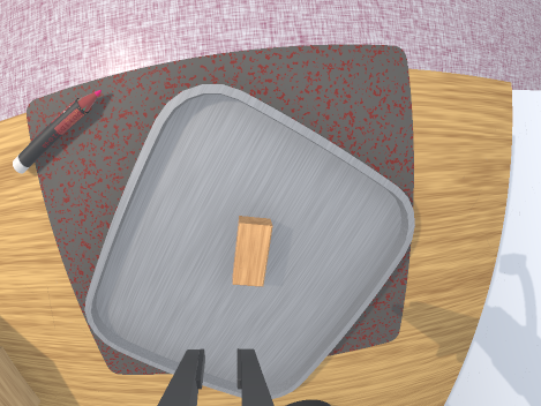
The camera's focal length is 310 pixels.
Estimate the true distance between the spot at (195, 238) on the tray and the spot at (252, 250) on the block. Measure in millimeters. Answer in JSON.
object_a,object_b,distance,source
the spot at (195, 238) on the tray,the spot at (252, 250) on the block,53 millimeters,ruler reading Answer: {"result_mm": 53}
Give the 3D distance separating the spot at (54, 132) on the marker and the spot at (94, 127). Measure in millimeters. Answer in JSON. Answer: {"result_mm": 35}
